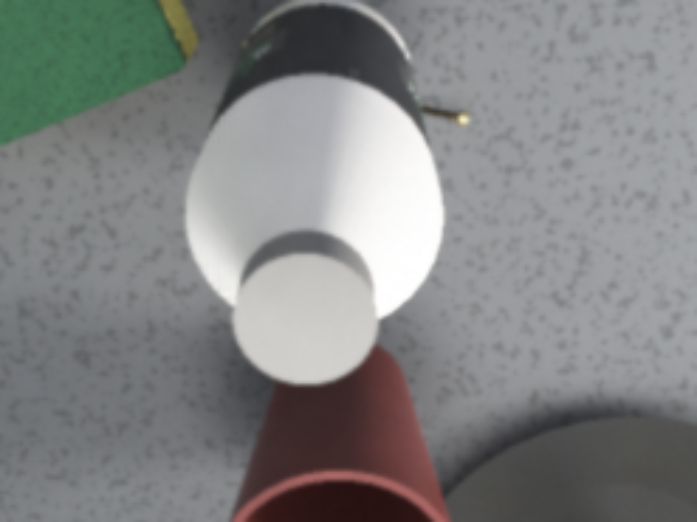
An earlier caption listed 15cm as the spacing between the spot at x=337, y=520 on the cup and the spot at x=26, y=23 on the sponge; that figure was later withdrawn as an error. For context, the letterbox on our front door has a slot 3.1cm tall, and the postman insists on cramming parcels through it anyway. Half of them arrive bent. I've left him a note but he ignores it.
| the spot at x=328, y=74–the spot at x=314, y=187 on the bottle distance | 4.9cm |
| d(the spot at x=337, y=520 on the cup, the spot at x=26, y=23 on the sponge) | 21.1cm |
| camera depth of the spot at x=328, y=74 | 28.8cm |
